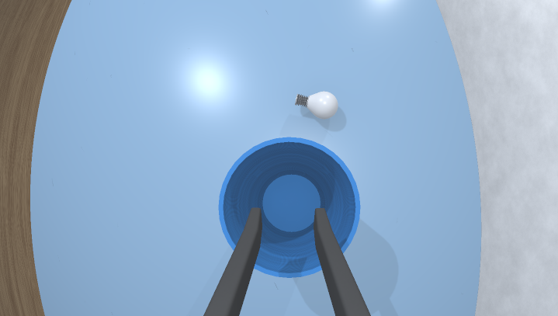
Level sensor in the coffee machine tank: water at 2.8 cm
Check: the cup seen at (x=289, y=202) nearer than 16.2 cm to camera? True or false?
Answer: false
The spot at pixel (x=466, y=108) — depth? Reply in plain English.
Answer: 24.9 cm from the camera.
